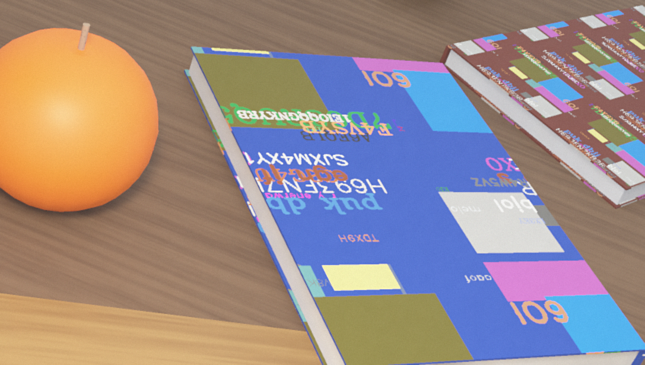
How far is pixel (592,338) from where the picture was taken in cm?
Approximately 49.4cm
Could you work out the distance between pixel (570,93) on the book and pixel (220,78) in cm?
Approximately 19.8cm
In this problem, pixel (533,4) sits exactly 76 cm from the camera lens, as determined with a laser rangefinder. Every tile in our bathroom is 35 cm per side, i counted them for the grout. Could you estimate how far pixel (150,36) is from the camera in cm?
Approximately 59.7cm
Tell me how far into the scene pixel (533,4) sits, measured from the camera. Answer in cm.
76cm
